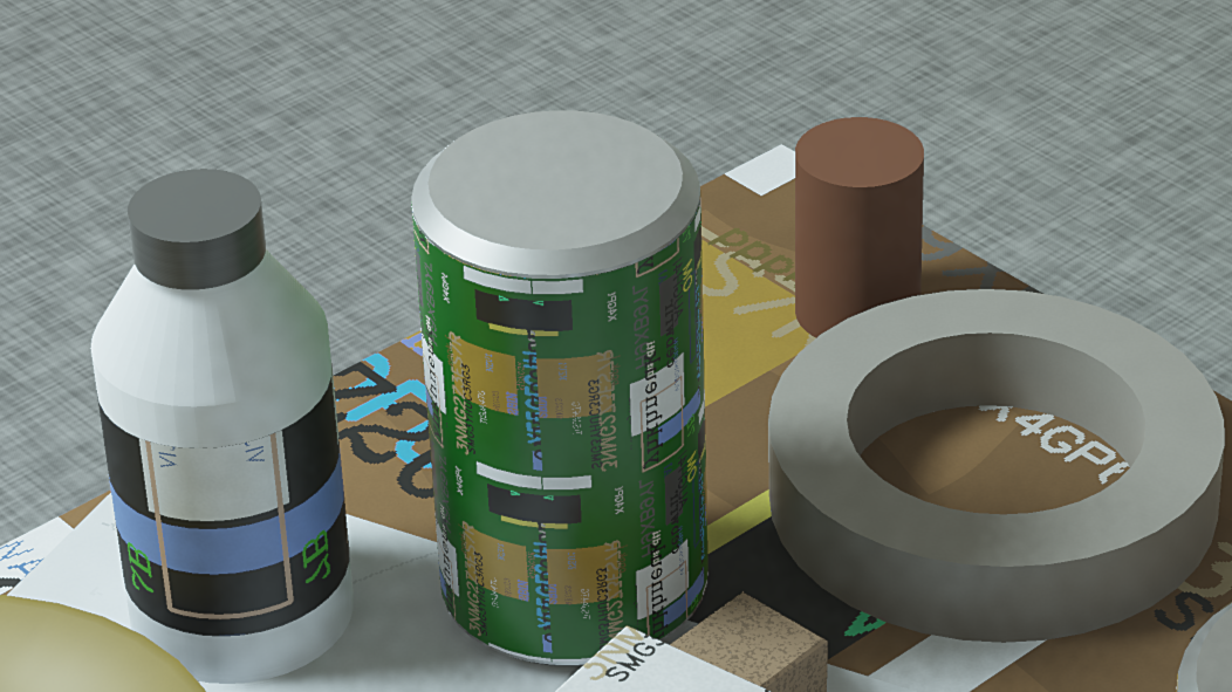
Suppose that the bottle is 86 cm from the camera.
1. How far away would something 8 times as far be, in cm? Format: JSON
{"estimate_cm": 688}
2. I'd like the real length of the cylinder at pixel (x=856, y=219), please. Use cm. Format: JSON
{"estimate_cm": 5.8}
